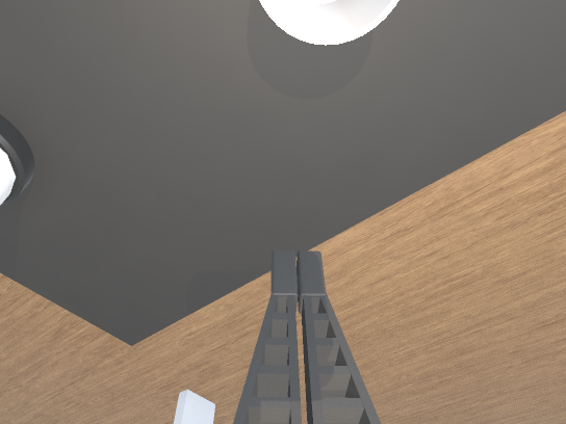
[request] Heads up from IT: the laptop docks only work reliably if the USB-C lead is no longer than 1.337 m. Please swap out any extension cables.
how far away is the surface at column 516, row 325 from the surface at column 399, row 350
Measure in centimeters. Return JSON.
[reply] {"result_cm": 57.6}
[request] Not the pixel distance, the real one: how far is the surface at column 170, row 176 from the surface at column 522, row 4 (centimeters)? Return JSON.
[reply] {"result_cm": 28.2}
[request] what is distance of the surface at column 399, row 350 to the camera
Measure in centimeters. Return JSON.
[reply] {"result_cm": 210.7}
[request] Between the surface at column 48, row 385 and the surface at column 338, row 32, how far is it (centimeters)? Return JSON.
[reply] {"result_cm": 272.9}
